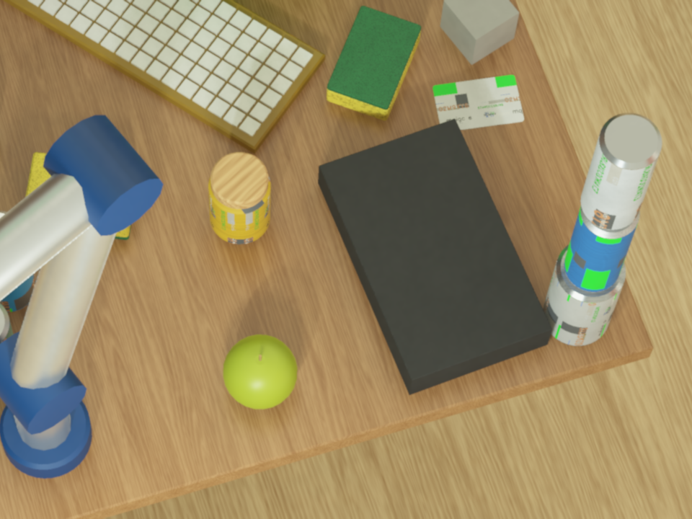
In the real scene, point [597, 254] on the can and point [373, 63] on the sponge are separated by 1.3 ft, point to point.
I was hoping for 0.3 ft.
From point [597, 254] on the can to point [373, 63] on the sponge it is 1.3 ft.
